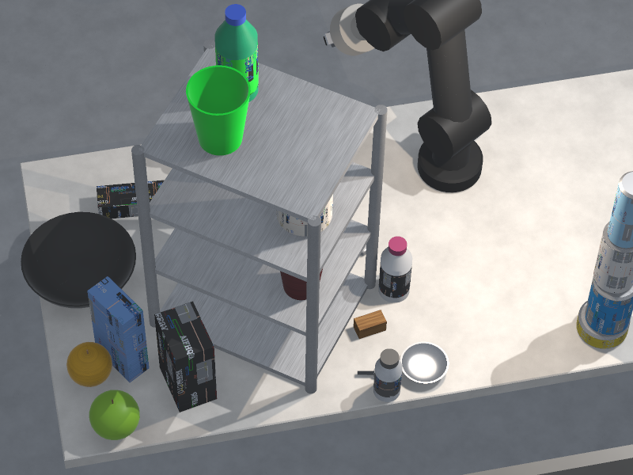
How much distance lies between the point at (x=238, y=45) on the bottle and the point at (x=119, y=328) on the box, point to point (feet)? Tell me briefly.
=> Just about 1.7ft.
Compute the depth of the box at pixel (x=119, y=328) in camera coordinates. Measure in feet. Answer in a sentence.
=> The depth is 10ft.
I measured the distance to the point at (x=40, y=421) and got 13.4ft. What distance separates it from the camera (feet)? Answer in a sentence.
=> It's 13.4ft, as stated.
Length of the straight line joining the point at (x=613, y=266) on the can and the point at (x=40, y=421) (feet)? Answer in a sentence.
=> I get 5ft.
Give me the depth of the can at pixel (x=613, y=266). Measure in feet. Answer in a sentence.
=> That's 9.9ft.
